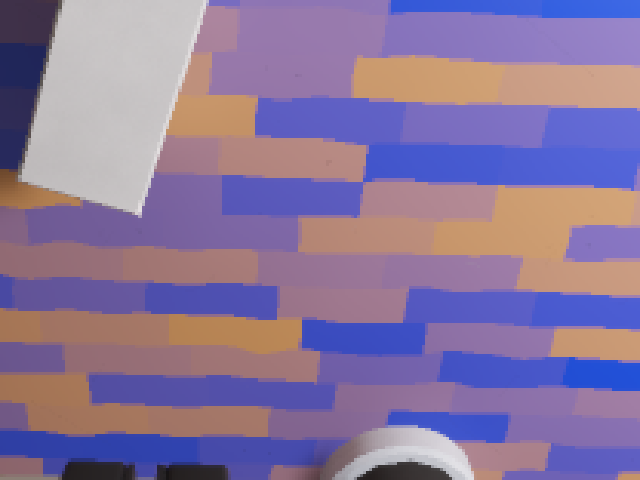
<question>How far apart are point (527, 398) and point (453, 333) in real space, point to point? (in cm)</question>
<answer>roughly 6.4cm</answer>
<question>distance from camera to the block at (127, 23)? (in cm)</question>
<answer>Estimated at 31cm.</answer>
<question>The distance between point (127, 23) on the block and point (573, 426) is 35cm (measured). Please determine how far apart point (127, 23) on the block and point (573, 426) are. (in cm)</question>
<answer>Straight line: 35cm.</answer>
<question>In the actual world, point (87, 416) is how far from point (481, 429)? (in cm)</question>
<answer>Straight line: 22.3cm.</answer>
